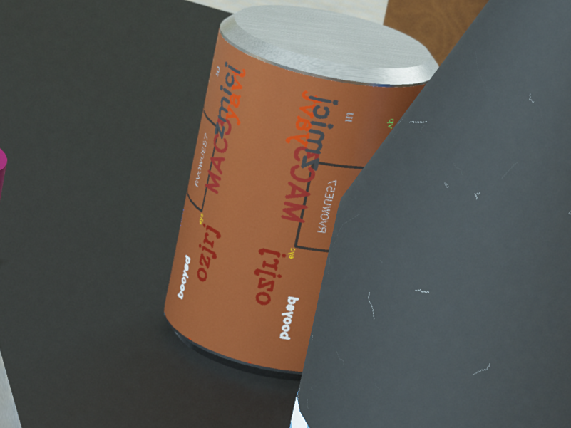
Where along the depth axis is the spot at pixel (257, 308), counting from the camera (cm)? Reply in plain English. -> The range from the camera to the spot at pixel (257, 308) is 88.9 cm.
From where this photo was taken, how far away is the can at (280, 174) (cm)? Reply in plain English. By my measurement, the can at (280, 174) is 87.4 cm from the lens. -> The camera is separated from the can at (280, 174) by 87.4 cm.
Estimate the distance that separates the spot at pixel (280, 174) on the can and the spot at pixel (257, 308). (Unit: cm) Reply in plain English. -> Between the spot at pixel (280, 174) on the can and the spot at pixel (257, 308), the distance is 4.6 cm.
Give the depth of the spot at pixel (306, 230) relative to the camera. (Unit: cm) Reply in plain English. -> The camera is separated from the spot at pixel (306, 230) by 87.9 cm.
